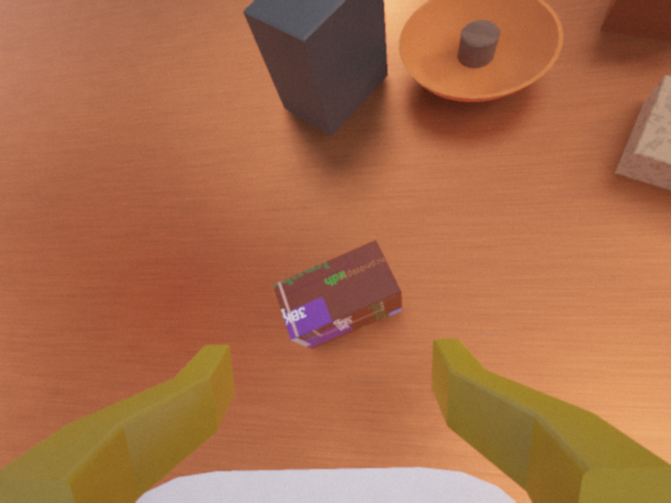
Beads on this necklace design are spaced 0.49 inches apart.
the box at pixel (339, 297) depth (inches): 8
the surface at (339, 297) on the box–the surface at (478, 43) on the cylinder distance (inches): 9
